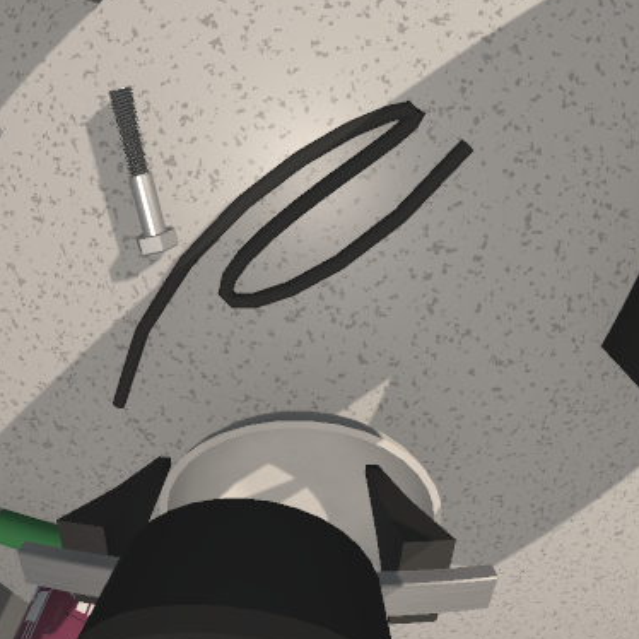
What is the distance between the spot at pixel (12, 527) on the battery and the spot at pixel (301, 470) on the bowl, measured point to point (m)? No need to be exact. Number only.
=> 0.16
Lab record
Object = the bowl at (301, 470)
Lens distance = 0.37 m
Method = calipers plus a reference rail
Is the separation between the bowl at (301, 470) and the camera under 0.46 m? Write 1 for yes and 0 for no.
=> 1
